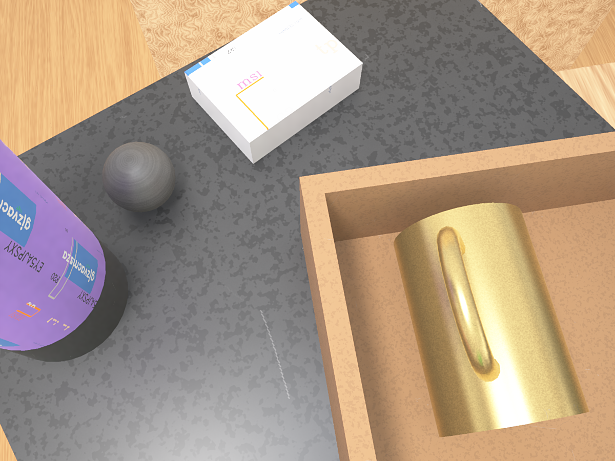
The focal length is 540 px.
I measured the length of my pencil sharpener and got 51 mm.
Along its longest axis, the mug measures 102 mm.
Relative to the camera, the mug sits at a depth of 248 mm.
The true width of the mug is 67 mm.
